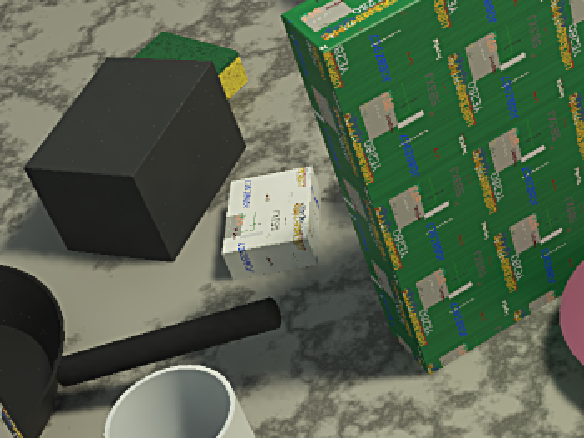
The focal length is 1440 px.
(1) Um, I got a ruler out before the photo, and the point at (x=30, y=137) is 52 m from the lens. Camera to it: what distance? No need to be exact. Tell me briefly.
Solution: 52 m can't be right. It looks like about 52 inches.
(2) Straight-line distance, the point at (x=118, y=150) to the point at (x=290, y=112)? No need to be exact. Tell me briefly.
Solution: I'd say 8 inches.
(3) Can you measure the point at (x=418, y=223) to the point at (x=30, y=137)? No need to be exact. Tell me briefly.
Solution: ~21 inches
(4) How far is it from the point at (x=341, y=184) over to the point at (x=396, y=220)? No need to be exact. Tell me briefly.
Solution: roughly 2 inches
